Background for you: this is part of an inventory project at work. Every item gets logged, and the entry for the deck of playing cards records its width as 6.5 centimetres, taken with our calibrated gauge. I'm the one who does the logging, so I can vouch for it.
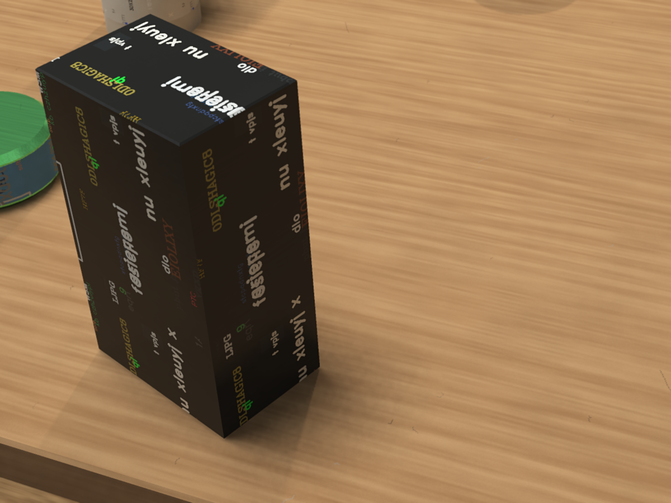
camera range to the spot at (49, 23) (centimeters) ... 89.3
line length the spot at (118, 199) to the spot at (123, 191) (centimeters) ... 0.8
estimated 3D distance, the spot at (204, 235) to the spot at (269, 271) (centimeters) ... 5
